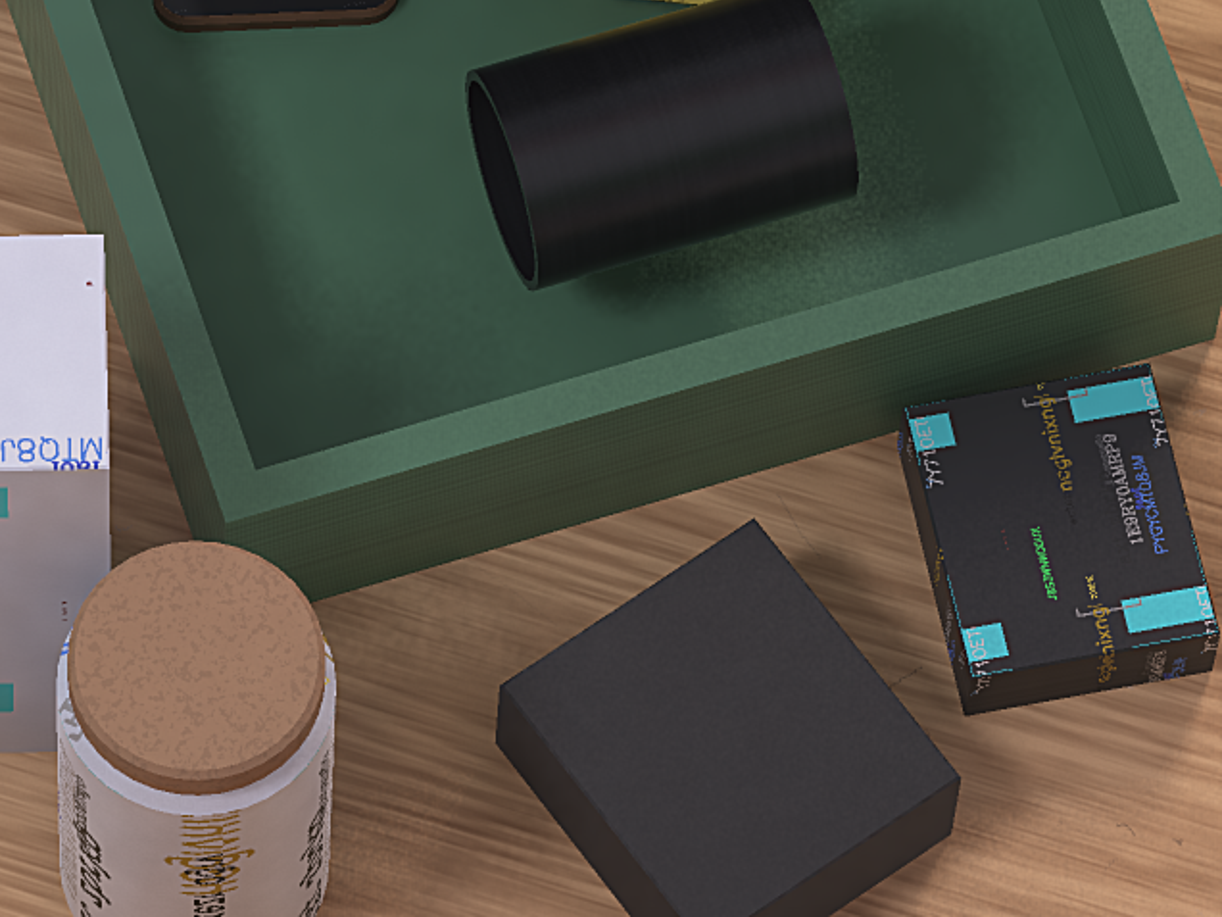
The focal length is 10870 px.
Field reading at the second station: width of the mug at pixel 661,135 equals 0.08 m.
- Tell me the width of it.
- 0.08 m wide.
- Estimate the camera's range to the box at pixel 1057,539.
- The camera is 3.81 m from the box at pixel 1057,539.
